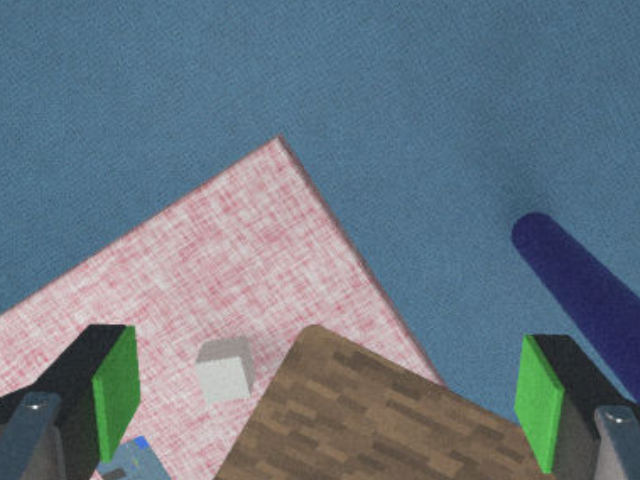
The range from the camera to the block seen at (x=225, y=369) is 48.5 centimetres.
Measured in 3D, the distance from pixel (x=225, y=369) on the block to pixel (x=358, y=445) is 14 centimetres.
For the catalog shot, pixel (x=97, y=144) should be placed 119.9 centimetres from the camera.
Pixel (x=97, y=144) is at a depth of 121.8 centimetres.
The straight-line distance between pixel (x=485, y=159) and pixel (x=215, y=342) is 82.6 centimetres.
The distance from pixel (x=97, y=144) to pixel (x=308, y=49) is 43.3 centimetres.
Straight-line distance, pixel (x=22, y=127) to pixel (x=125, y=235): 85 centimetres.
